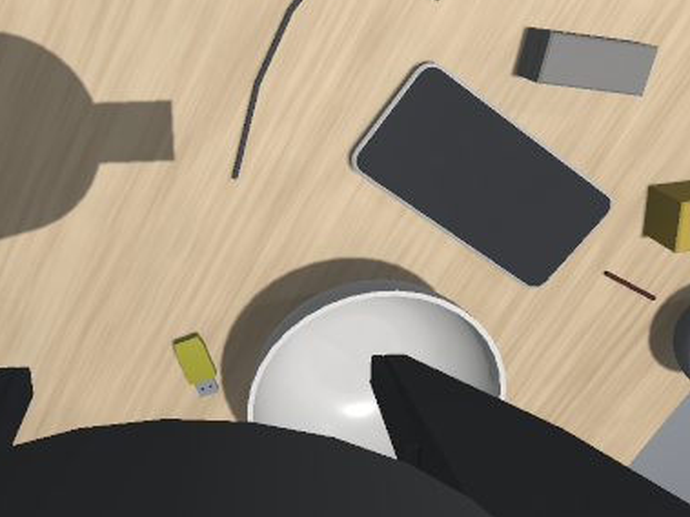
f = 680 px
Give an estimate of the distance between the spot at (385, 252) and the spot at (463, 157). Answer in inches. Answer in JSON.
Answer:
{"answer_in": 2.8}
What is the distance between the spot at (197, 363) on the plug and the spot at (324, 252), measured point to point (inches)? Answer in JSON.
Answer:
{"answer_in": 4}
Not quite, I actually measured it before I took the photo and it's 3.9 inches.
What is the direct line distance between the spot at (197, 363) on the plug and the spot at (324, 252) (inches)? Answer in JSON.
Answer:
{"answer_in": 3.9}
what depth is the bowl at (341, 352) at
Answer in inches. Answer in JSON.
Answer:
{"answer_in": 16.5}
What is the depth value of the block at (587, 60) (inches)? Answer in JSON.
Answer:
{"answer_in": 13.8}
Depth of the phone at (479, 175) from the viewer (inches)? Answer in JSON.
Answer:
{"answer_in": 15.1}
